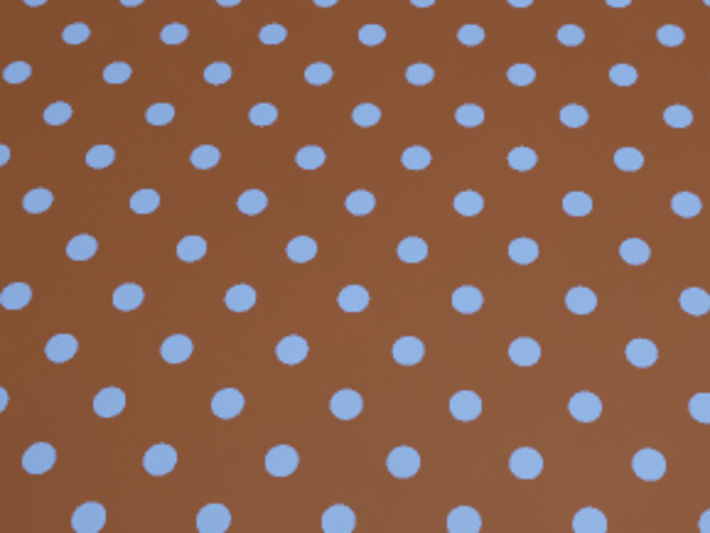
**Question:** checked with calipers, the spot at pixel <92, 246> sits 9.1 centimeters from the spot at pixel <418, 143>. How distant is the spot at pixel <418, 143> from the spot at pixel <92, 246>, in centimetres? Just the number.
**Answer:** 9.1

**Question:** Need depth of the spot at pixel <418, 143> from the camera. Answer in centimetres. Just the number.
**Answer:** 30.9

